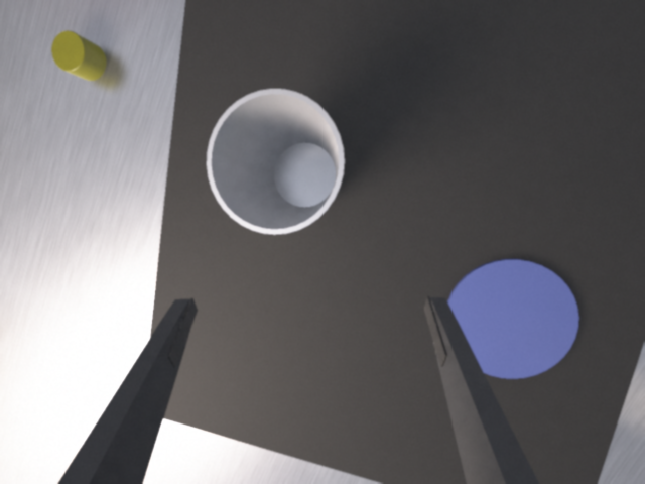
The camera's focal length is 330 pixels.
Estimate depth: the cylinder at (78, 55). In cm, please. About 29.2 centimeters
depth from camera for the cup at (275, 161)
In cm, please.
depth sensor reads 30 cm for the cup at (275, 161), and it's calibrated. 30 centimeters
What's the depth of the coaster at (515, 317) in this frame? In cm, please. About 28.4 centimeters
